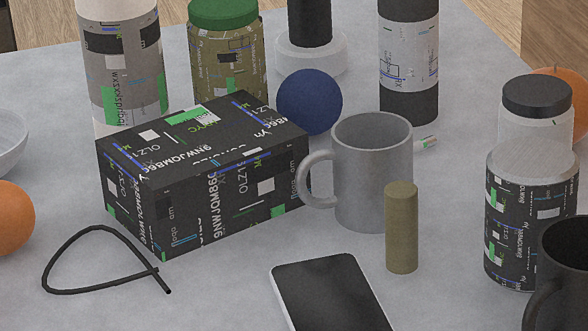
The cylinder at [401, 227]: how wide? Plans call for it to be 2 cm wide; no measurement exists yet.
2.7 cm
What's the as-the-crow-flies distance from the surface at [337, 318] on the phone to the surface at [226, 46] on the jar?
33.4 cm
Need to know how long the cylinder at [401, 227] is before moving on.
8.1 cm
